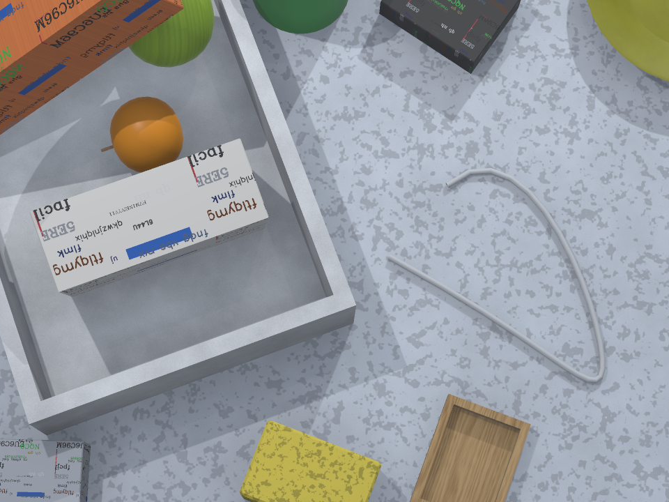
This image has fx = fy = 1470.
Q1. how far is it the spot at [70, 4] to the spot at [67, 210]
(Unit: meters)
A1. approx. 0.153 meters

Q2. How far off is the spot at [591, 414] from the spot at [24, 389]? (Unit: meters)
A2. approx. 0.445 meters

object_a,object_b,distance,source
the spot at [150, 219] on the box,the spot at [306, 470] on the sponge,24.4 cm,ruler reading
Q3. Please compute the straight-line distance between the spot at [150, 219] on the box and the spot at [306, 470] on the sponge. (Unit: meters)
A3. 0.244 meters

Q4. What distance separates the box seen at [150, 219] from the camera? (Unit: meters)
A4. approx. 1.192 meters

